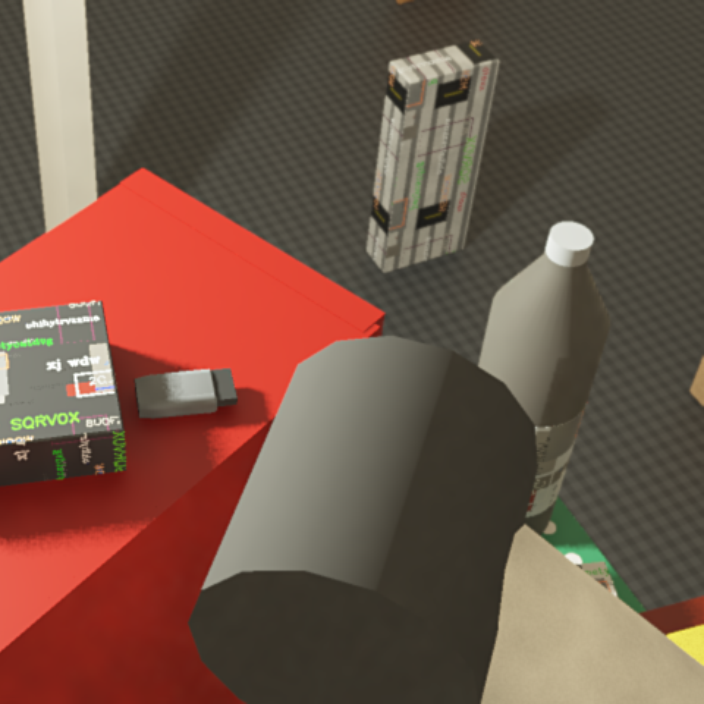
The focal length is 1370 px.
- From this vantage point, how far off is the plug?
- roughly 593 mm
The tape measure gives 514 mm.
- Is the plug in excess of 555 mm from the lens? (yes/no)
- no
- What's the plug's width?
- roughly 17 mm
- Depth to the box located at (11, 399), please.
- roughly 491 mm
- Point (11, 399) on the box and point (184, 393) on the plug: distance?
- roughly 65 mm
